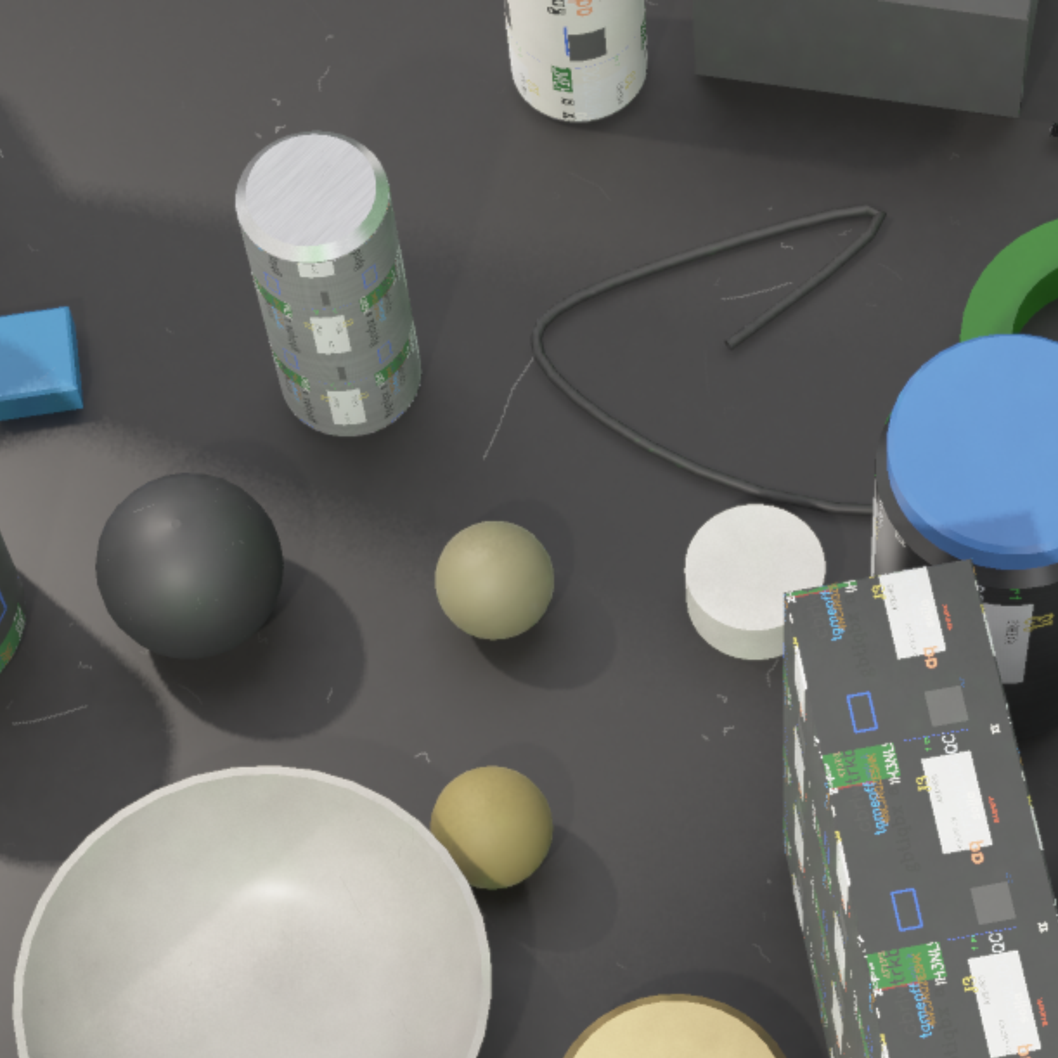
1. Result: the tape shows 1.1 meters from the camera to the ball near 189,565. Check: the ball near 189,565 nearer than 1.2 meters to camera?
Yep.
